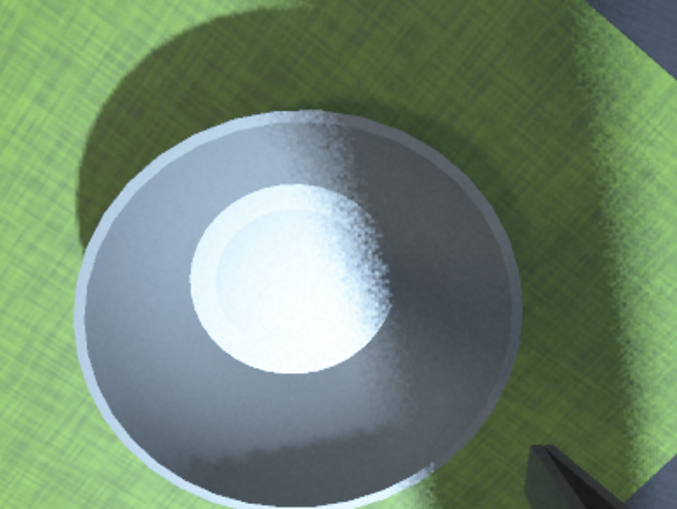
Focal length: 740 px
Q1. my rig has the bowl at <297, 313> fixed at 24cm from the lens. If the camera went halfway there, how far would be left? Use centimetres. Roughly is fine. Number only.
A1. 12

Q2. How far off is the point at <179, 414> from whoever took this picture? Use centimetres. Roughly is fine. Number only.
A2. 23

